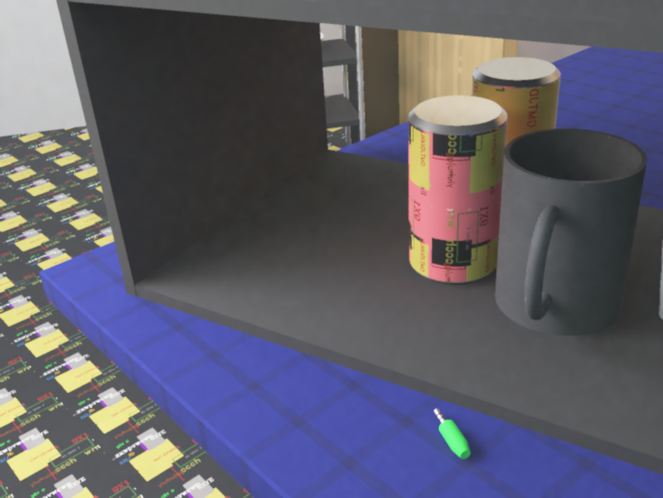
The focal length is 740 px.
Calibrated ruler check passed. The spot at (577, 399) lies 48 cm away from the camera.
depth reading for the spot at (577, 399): 48 cm
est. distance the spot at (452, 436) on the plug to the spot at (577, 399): 8.8 cm
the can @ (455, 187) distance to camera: 55.4 cm
